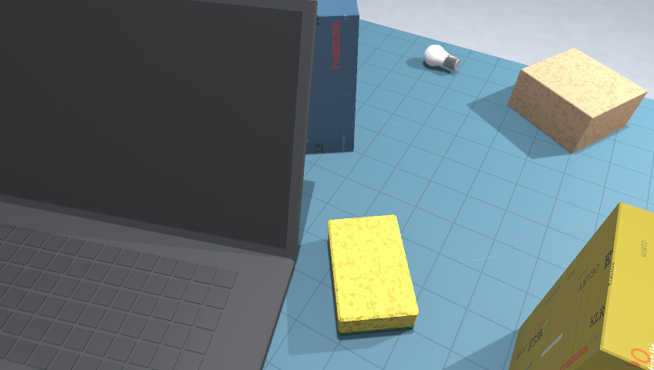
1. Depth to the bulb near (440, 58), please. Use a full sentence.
The distance between the lens and the bulb near (440, 58) is 22.8 inches.
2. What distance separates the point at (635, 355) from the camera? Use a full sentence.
The point at (635, 355) sits 7.1 inches from the camera.
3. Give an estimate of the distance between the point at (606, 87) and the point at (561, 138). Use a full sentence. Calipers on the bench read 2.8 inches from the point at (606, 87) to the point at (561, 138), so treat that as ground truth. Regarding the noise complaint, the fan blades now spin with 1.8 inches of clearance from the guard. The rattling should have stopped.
The straight-line distance between the point at (606, 87) and the point at (561, 138) is 2.8 inches.
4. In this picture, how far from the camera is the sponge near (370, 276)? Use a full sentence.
The distance from the camera to the sponge near (370, 276) is 14.2 inches.
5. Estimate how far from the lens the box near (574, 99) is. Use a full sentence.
Measured from the camera, the box near (574, 99) is 18.5 inches away.
